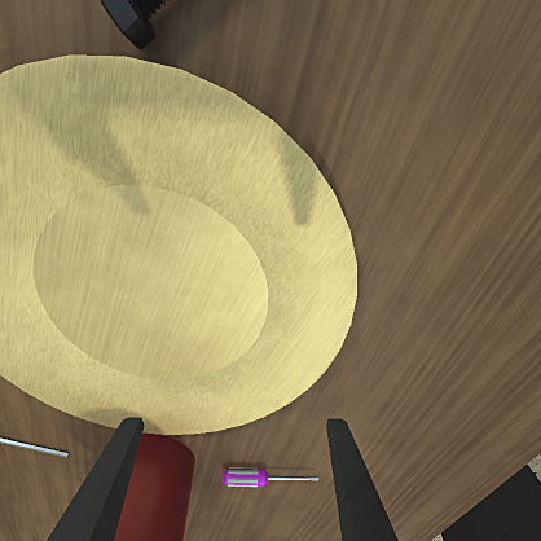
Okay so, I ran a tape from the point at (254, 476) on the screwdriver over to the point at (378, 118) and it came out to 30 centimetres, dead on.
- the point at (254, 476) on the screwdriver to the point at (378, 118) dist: 30 centimetres
